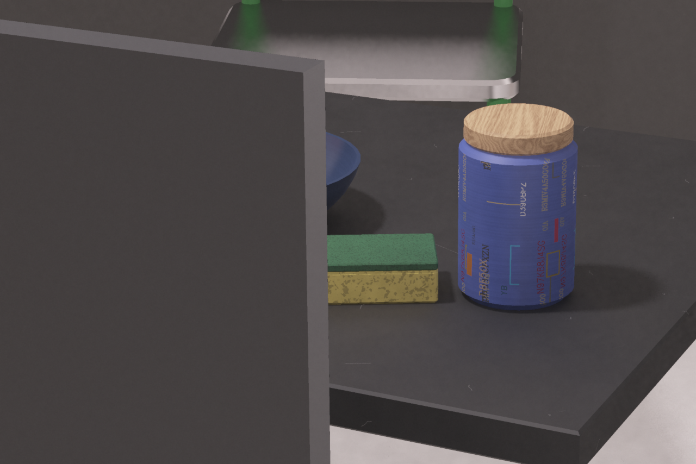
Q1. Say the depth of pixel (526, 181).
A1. Maybe 1.533 m.

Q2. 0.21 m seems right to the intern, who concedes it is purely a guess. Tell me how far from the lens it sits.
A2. 1.533 m or so.

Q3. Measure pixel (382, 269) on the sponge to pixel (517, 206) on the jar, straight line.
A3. Somewhere around 0.107 m.

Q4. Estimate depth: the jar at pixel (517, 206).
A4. The jar at pixel (517, 206) sits about 1.539 m away.

